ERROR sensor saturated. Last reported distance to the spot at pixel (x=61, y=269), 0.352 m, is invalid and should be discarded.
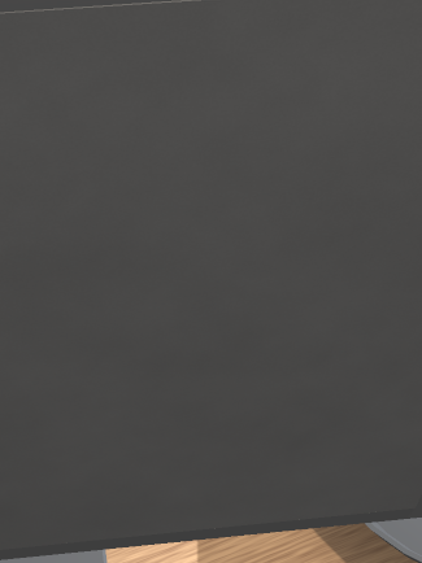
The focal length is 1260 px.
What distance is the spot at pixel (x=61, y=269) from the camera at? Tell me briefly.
0.393 m.
